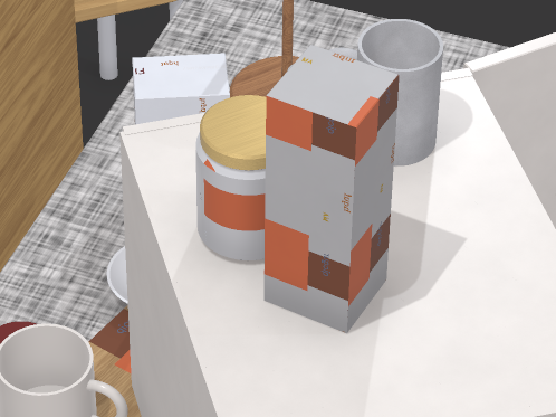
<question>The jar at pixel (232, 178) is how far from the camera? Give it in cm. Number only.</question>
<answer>169</answer>
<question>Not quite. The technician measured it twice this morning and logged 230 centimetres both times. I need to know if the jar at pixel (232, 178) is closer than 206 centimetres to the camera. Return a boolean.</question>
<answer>false</answer>
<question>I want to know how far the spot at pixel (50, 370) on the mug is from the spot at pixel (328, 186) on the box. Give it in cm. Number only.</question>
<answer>74</answer>
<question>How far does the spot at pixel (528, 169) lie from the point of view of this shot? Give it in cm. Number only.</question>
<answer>280</answer>
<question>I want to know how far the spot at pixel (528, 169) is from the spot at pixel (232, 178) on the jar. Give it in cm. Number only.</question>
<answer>61</answer>
